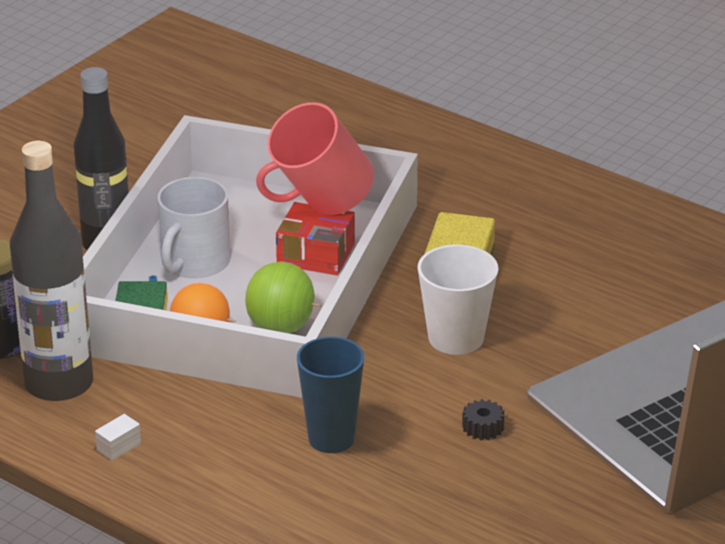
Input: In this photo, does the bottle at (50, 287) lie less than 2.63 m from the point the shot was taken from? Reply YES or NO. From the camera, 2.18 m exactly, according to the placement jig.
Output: YES
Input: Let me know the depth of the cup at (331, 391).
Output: 2.14 m
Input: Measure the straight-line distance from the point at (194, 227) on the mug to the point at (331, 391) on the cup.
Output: 0.32 m
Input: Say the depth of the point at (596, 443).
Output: 2.19 m
